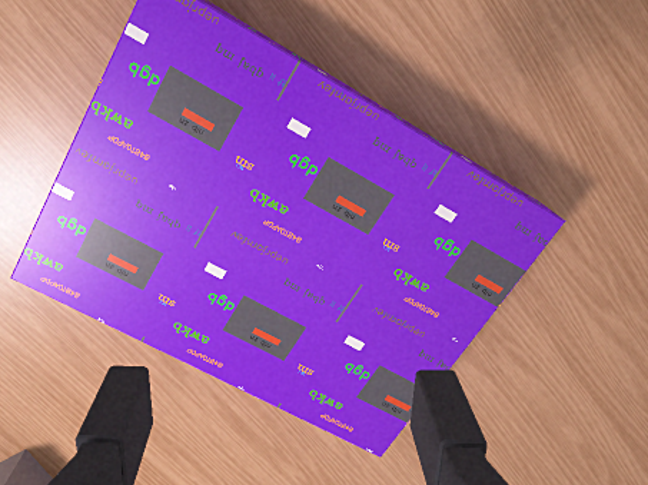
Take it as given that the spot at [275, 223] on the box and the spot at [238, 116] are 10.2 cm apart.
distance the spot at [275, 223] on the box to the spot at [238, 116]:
10.2 cm.
